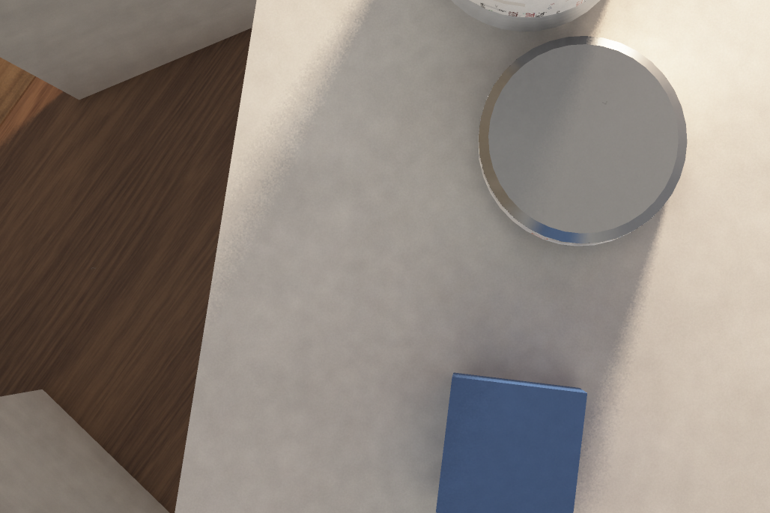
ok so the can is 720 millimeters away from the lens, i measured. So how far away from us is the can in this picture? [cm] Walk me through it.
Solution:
Distance ≈ 72.0 cm, as given
No estimate is needed, so the answer is 72.0 cm.
